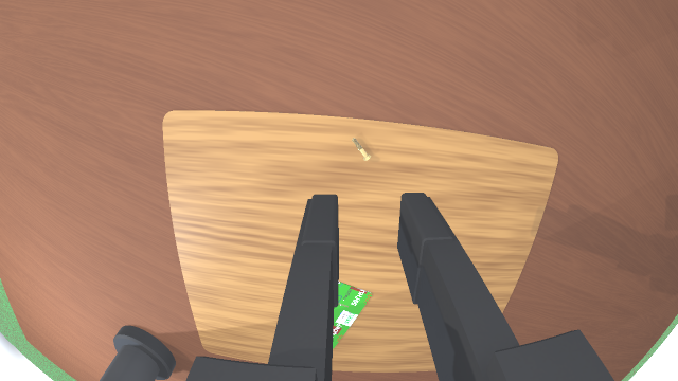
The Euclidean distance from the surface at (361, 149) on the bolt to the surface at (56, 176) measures 12.5 inches.
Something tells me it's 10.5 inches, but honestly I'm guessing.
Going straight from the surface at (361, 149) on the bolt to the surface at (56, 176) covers 12.5 inches.
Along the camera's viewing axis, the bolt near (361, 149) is 7.8 inches out.
